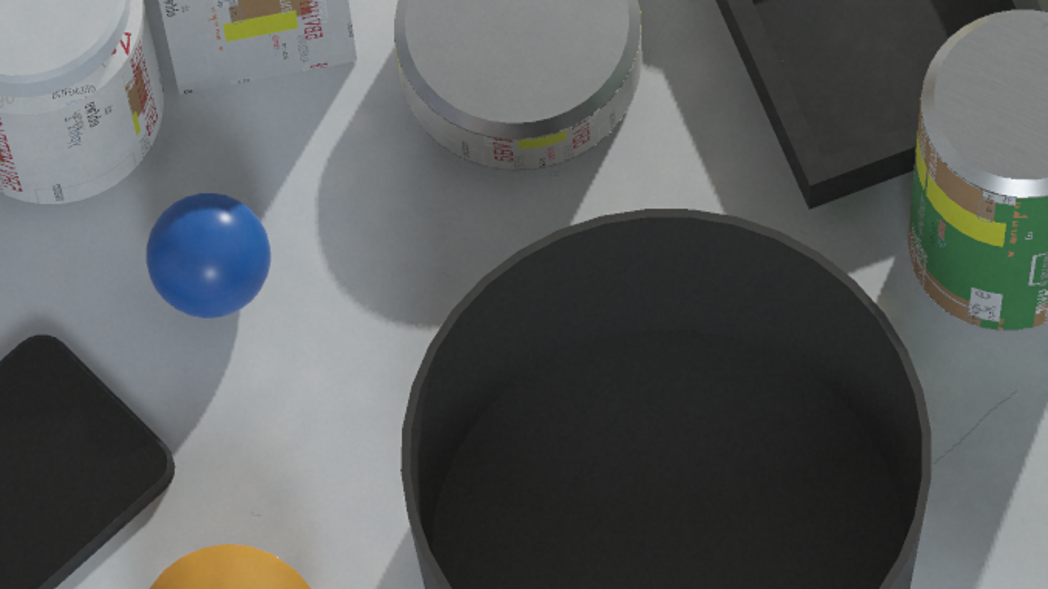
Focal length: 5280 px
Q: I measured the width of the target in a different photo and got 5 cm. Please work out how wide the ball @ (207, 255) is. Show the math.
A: Distance from the camera ≈ 179.3 cm
Endpoints: (146, 255), (269, 255)
Apparent size = 269 - 146 = 123 px
Actual size = distance from the camera × apparent size / focal length = 179.3 × 123 / 5280 = 4.2 cm
